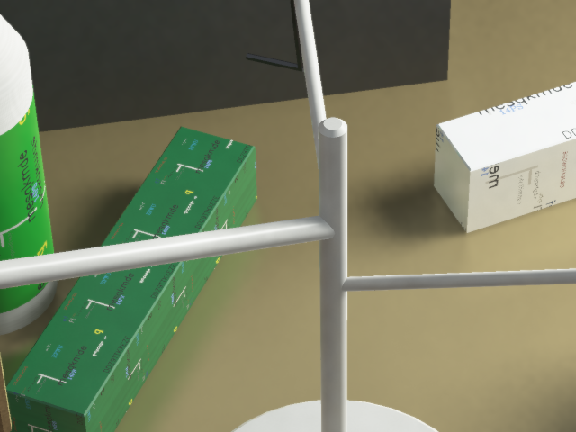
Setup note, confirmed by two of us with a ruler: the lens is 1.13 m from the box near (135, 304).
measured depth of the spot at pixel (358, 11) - 1.26 m
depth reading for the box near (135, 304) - 1.13 m
